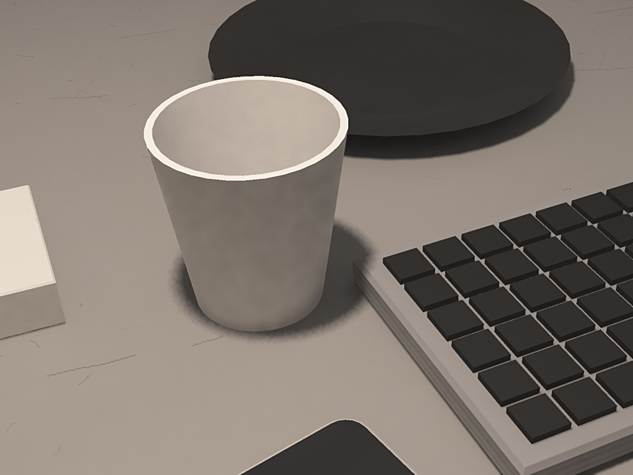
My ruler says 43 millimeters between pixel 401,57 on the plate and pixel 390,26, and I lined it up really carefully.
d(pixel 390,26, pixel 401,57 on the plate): 43 millimeters
